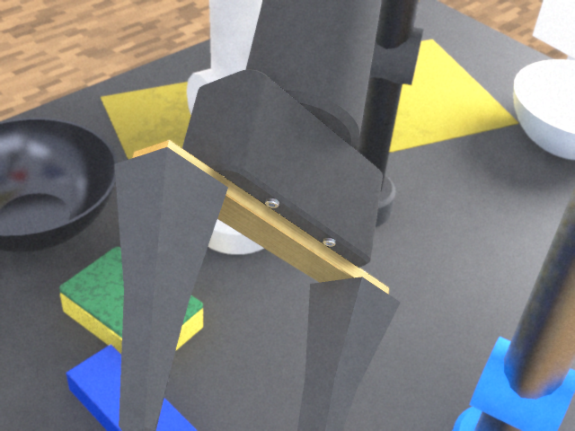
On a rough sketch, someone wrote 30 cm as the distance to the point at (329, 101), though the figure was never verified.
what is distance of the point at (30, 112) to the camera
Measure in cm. 94.3cm
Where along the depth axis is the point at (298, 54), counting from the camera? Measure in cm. 30.9cm
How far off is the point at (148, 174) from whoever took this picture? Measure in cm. 25.5cm
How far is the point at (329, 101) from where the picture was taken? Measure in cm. 30.3cm
